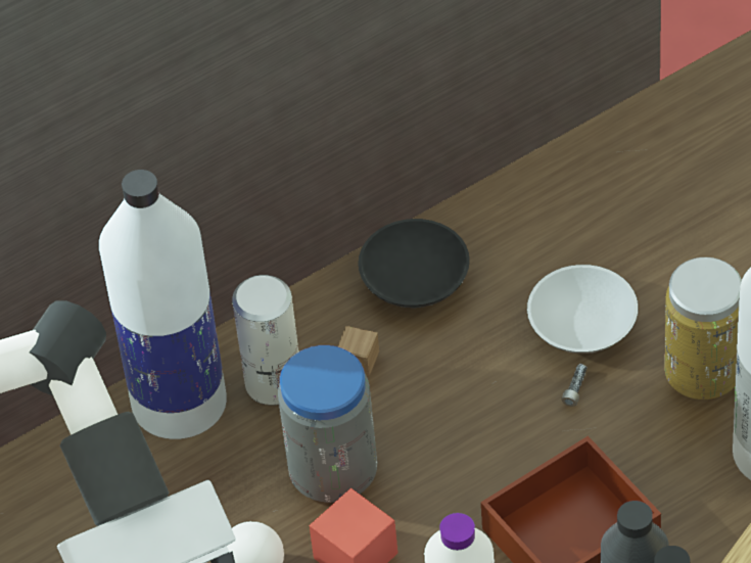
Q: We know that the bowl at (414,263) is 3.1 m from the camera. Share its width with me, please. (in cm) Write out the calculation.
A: Distance = 310.0 cm (given)
Edge pixels: (358, 263), (468, 263)
Apparent span = 468 − 358 = 110 px
Focal length ≈ 3280 px
True span = distance × apparent span ÷ focal length = 310.0 × 110 ÷ 3280 = 10.4 cm
